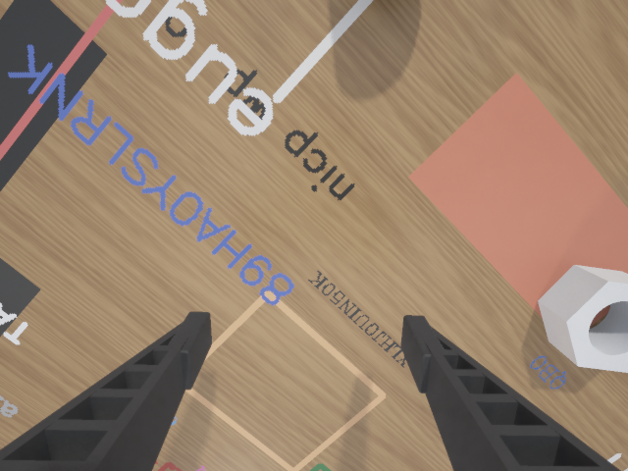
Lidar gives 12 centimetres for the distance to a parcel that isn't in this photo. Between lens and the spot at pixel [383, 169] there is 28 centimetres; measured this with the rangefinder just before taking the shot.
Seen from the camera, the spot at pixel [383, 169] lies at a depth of 28 centimetres.
